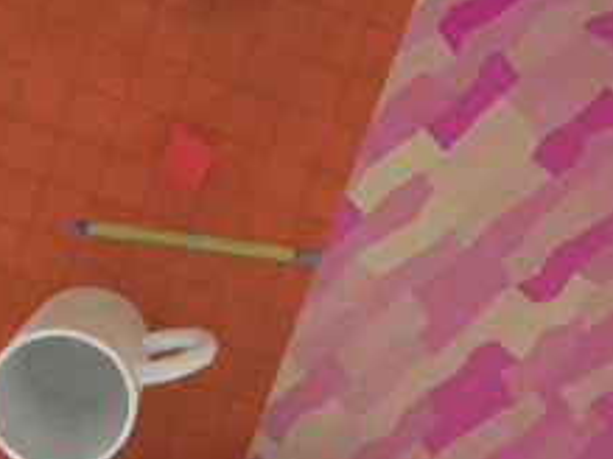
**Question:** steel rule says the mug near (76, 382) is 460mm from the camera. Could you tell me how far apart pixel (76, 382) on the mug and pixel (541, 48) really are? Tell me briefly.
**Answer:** A straight line from pixel (76, 382) on the mug to pixel (541, 48) would be 344mm long.

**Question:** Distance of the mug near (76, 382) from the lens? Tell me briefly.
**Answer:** Seen from the camera, the mug near (76, 382) lies at a depth of 460mm.

